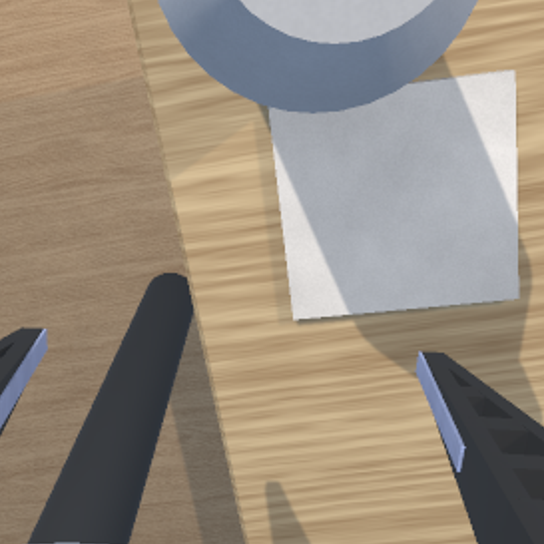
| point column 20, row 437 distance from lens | 51.9 in |
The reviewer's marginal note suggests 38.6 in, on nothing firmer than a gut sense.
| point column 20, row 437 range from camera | 51.9 in |
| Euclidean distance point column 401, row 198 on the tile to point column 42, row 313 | 42.7 in |
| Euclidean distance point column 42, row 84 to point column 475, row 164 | 38.6 in |
